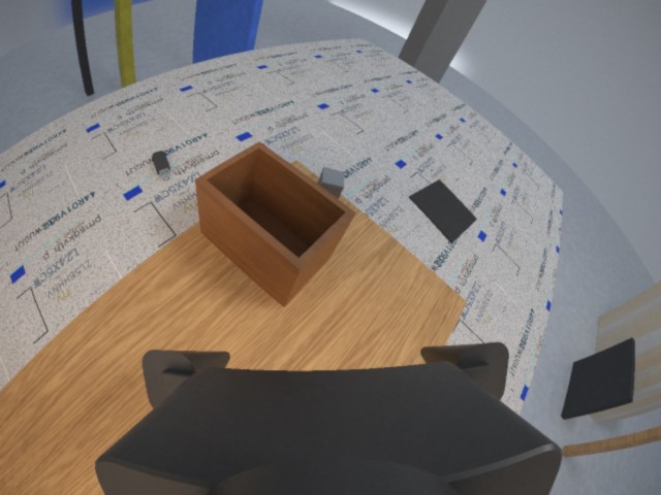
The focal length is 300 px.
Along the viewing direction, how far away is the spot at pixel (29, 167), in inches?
Depth: 9.7 inches.
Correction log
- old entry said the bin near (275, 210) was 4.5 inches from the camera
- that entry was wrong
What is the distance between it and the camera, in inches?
That's 12.1 inches.
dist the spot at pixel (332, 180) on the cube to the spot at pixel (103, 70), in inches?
Looks like 95.6 inches.
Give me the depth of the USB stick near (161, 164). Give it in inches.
About 11.9 inches from the camera.
